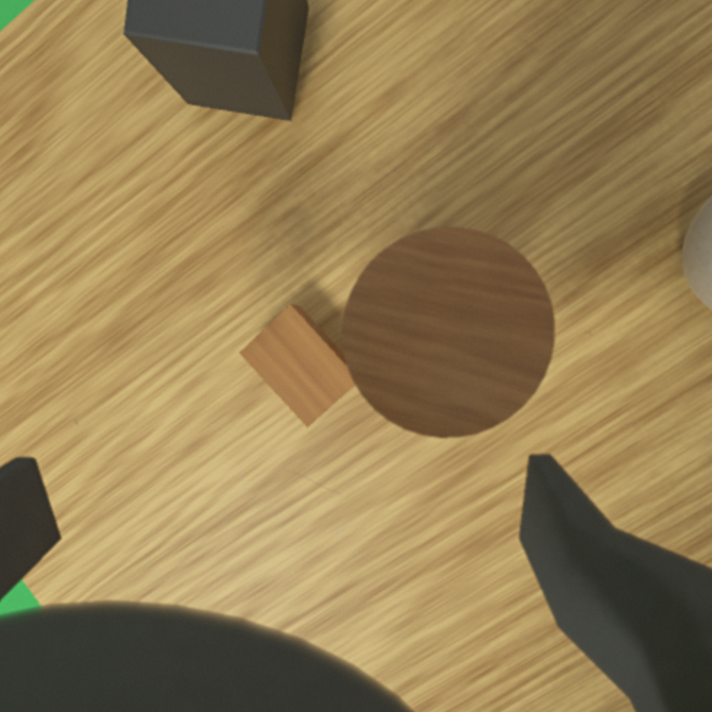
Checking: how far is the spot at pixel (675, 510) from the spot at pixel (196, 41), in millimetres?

Estimated: 253 mm.

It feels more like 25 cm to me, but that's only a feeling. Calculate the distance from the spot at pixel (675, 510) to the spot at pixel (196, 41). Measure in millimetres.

I get 253 mm.

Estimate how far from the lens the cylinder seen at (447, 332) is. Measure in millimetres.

Looks like 97 mm.

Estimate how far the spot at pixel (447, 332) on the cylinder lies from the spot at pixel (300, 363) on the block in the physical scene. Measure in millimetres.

Just about 84 mm.

